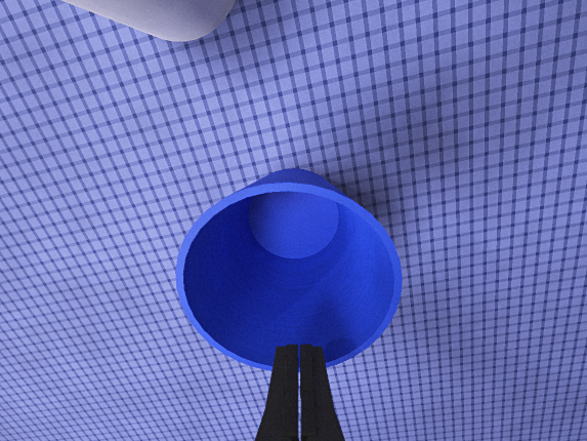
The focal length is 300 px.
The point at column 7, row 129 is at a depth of 18 centimeters.
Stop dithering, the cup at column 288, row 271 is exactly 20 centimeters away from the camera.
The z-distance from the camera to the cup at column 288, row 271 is 20 centimeters.
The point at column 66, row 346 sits 26 centimeters from the camera.
